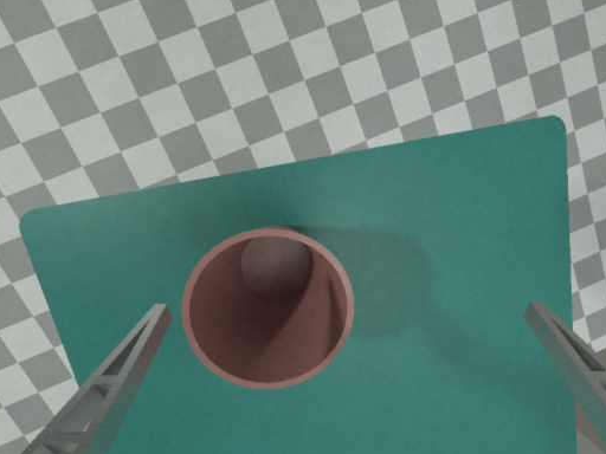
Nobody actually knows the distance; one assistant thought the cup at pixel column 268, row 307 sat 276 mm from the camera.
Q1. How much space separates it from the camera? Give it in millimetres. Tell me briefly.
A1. It's 201 mm away.

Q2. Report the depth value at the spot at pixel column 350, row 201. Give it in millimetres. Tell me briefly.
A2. Depth: 212 mm.

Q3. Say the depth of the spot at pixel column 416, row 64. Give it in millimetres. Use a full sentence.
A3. The camera is 200 mm from the spot at pixel column 416, row 64.

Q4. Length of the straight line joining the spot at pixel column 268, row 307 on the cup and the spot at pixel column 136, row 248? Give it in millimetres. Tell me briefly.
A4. It comes to 91 mm.

